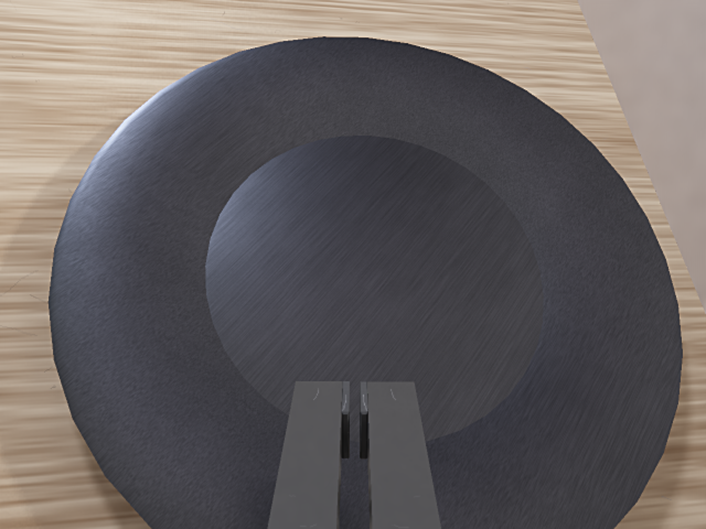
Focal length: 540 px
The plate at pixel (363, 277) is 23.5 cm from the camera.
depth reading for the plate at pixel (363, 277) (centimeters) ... 23.5
